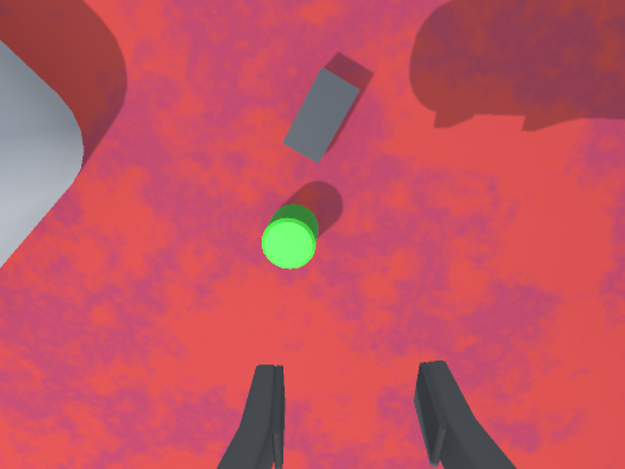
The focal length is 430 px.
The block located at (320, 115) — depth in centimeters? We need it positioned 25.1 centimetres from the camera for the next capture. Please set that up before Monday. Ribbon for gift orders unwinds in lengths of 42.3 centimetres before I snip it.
18.6 centimetres
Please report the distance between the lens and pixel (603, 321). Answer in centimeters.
22.4 centimetres
